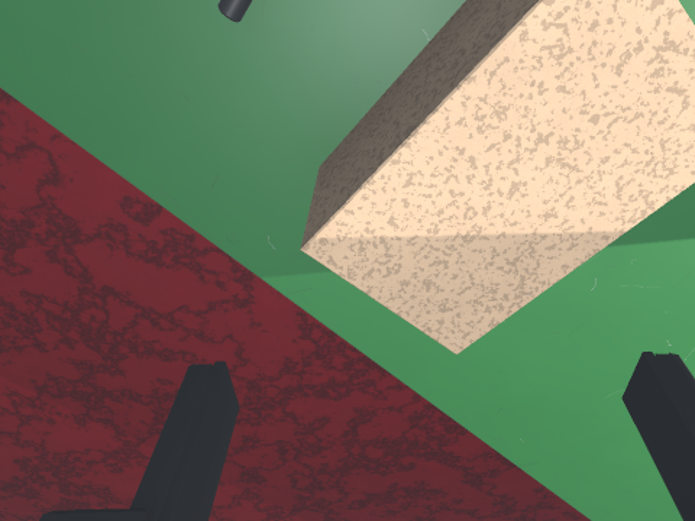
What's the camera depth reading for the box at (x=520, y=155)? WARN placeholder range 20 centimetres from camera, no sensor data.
It's roughly 16.1 centimetres from the lens.
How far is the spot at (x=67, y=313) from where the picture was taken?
Looks like 117.9 centimetres.
